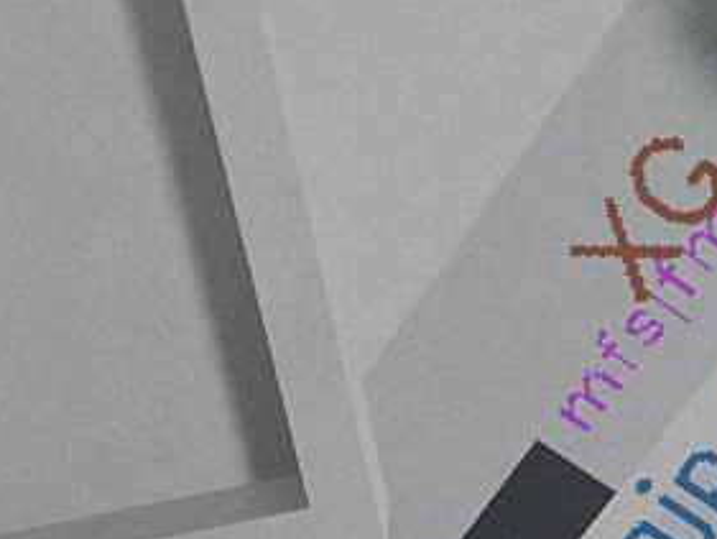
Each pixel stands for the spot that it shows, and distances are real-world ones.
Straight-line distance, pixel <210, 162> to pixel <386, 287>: 2.6cm.
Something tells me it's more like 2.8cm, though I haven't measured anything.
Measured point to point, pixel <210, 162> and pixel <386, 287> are 2.6cm apart.
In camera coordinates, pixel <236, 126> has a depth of 9.8cm.
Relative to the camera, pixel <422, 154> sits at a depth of 11.3cm.
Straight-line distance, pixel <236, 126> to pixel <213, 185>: 1.5cm.
